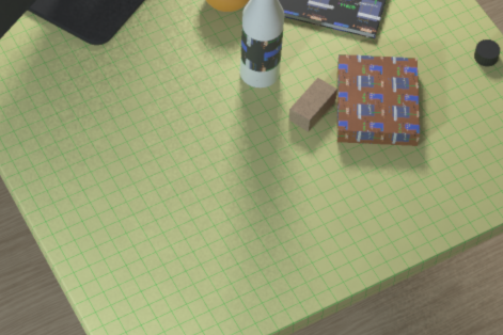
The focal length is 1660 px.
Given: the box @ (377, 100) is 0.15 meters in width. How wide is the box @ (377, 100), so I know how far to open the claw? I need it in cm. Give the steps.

Real span ≈ 15.0 cm, as given
Answer: 15.0 cm
